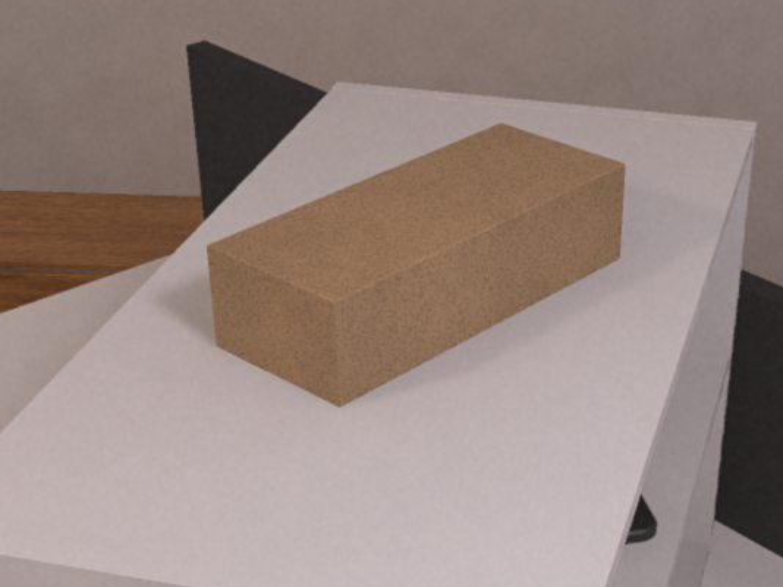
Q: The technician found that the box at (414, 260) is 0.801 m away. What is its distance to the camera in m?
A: 0.801 metres
